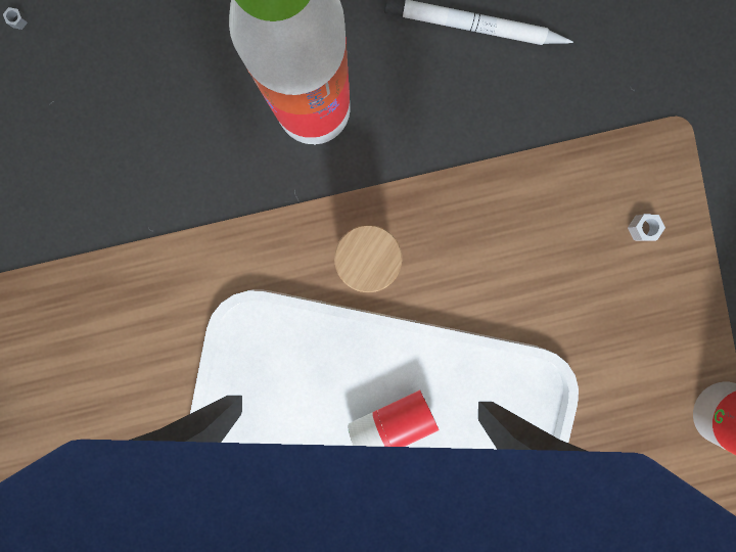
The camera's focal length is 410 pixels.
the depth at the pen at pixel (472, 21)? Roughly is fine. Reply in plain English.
The camera is 0.25 m from the pen at pixel (472, 21).
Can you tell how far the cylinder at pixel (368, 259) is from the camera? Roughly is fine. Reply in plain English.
Roughly 0.2 m.
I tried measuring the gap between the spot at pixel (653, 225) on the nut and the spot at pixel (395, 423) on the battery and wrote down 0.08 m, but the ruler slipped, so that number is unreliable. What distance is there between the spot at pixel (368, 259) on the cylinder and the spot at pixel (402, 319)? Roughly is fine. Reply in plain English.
That's roughly 0.07 m.
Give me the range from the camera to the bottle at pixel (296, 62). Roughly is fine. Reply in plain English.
The depth is 0.16 m.
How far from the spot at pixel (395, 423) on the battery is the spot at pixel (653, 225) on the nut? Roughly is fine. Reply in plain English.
That's roughly 0.21 m.
